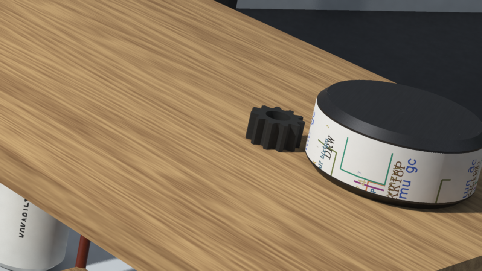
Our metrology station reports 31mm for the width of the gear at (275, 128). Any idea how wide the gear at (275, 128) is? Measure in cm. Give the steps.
Real size = 3.1 cm (given)
There's nothing to calculate: the width is 3.1 cm.
